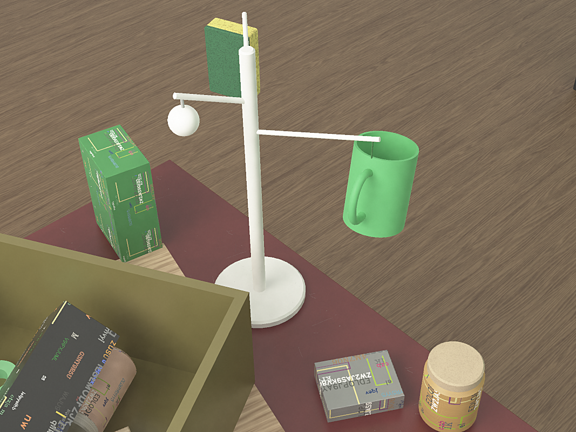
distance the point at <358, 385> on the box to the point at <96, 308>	344 mm.
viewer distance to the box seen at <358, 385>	1072 mm.
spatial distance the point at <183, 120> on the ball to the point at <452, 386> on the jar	429 mm.
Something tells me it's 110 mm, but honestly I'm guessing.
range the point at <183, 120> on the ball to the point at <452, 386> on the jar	429 mm.
